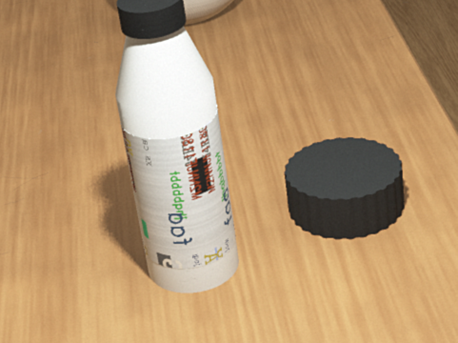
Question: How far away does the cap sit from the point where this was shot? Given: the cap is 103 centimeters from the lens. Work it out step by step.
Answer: Depth: about 103.0 cm, as given
So the depth is 103.0 cm.
